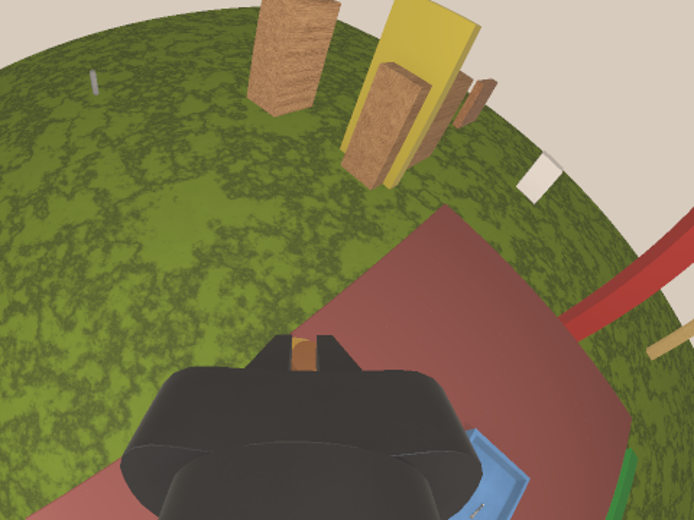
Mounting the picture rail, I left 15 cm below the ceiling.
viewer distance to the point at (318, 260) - 149.1 cm.
